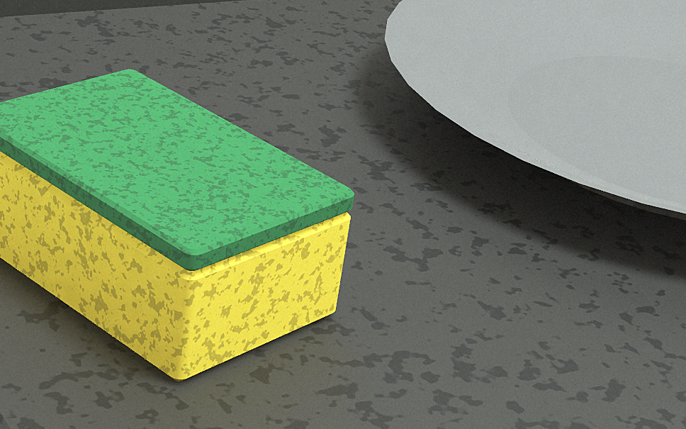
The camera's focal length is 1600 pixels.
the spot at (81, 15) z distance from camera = 24 inches.
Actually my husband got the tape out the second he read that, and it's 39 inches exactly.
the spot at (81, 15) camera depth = 39 inches.
